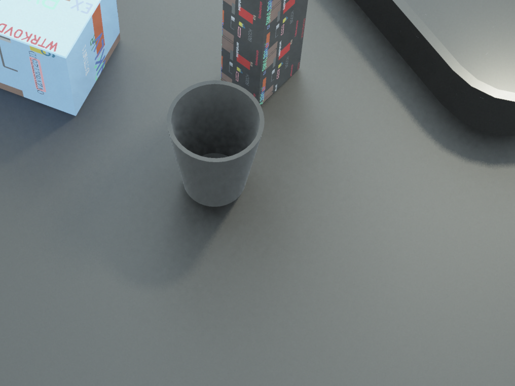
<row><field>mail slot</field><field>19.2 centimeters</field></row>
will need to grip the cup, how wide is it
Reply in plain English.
In reality, the cup is 6.1 centimeters wide.

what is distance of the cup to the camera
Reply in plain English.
The z-distance from the camera to the cup is 81.7 centimeters.

